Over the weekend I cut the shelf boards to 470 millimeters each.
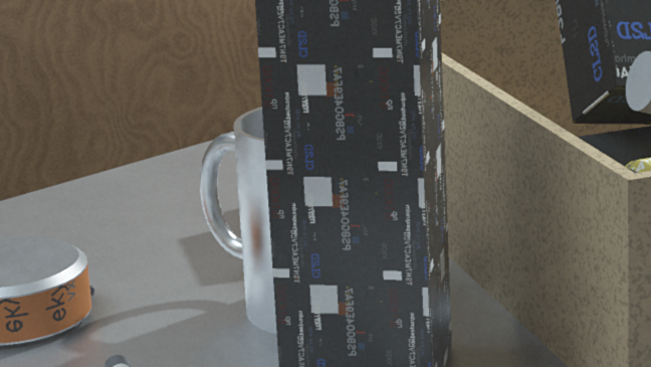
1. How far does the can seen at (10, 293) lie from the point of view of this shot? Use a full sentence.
Relative to the camera, the can seen at (10, 293) sits at a depth of 921 millimeters.
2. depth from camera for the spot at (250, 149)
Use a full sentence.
The spot at (250, 149) has a depth from the camera of 905 millimeters.
